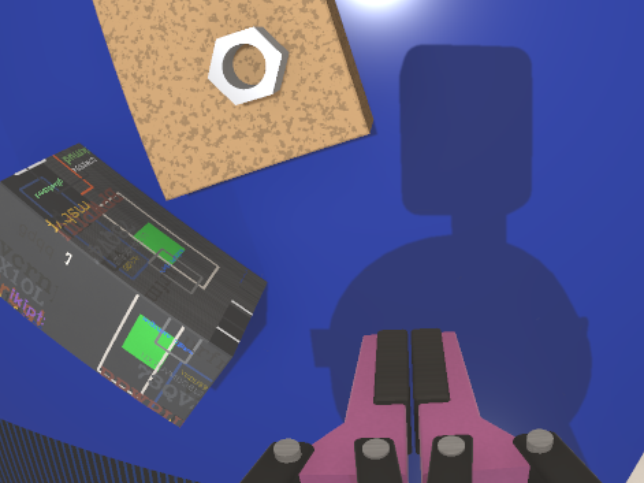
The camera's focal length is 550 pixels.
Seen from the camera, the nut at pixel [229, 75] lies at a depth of 19.8 centimeters.
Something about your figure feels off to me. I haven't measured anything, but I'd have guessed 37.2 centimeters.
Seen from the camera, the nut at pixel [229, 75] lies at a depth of 19.8 centimeters.
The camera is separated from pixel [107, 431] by 34.3 centimeters.
